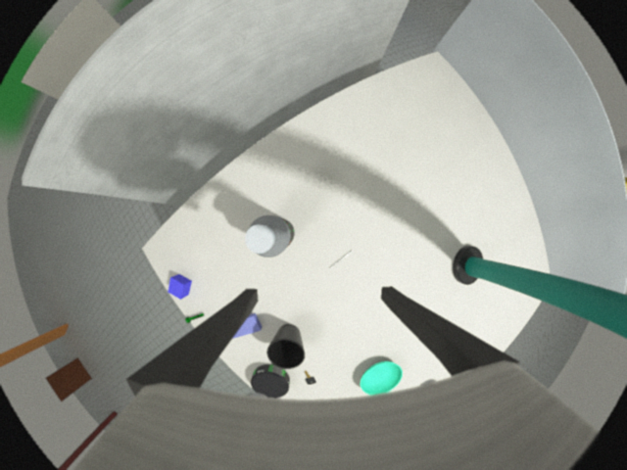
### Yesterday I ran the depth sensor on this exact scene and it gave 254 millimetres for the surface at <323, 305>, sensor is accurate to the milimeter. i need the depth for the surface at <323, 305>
254 millimetres

